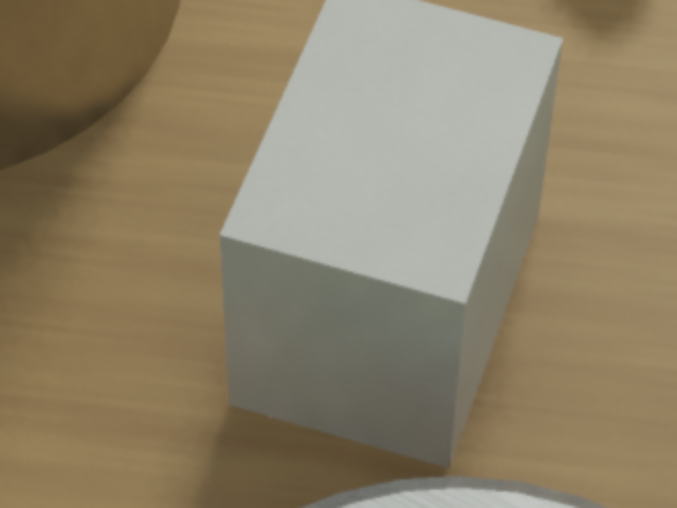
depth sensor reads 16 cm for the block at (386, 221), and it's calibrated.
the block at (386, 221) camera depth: 16 cm
